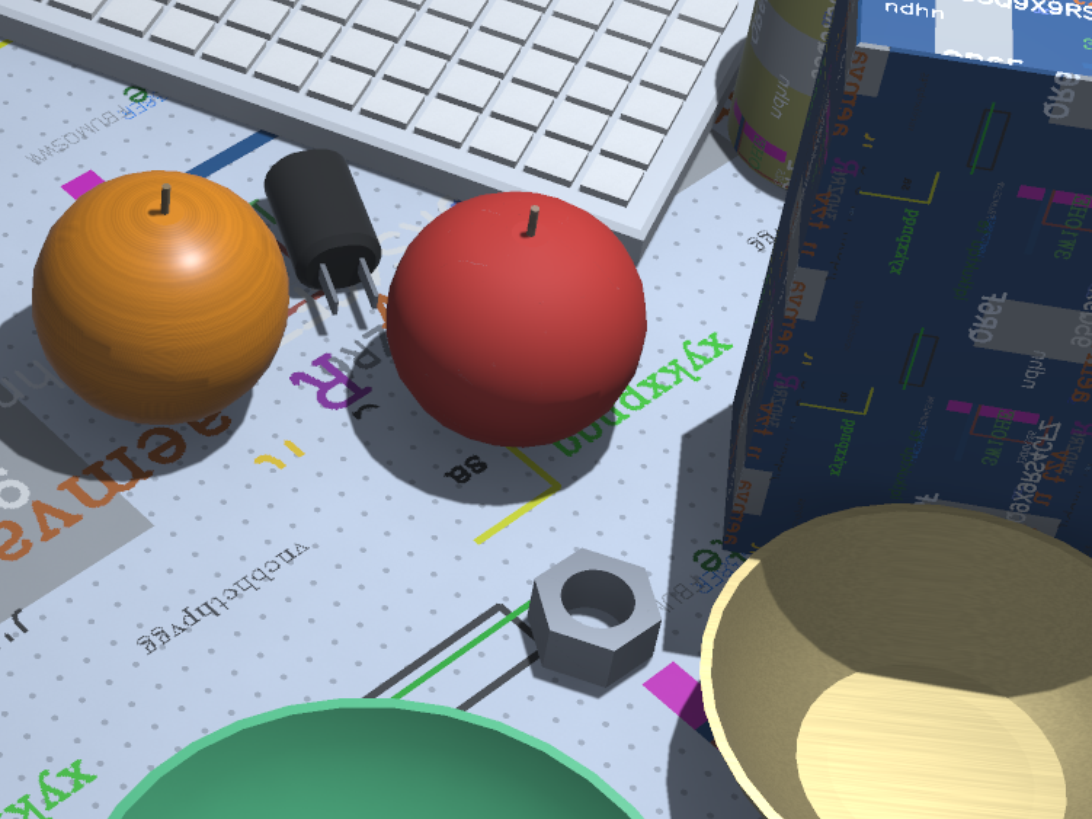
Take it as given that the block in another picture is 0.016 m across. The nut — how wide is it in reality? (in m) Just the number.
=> 0.036
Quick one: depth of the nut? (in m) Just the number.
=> 0.864
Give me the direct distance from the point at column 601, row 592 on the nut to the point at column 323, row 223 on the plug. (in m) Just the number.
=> 0.151
